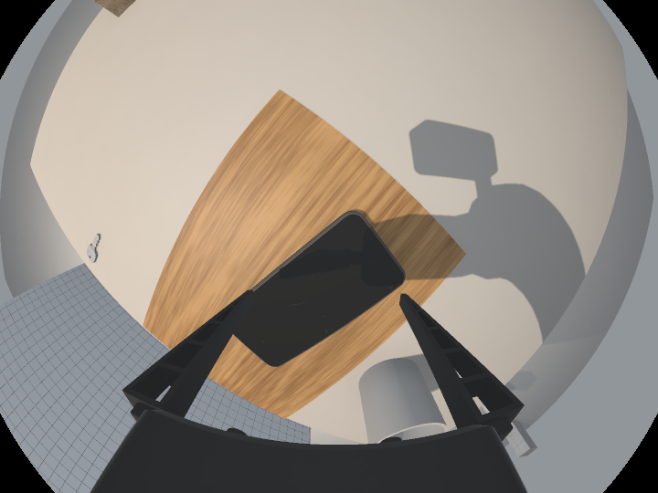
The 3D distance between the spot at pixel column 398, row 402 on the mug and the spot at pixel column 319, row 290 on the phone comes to 11.6 cm.
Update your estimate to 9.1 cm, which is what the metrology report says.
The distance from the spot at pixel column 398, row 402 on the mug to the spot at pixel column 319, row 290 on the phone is 9.1 cm.
